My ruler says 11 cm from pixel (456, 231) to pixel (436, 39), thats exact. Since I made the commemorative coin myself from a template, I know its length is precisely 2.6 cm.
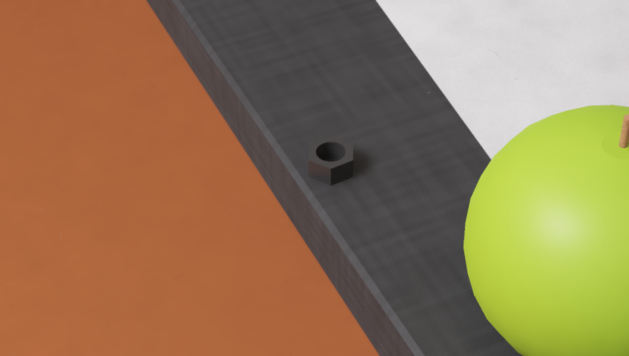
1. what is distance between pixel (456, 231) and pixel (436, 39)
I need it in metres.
I'll go with the given 0.11 m.
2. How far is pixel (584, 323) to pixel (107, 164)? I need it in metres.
1.466 m
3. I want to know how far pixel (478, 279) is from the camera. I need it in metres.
Depth: 0.378 m.
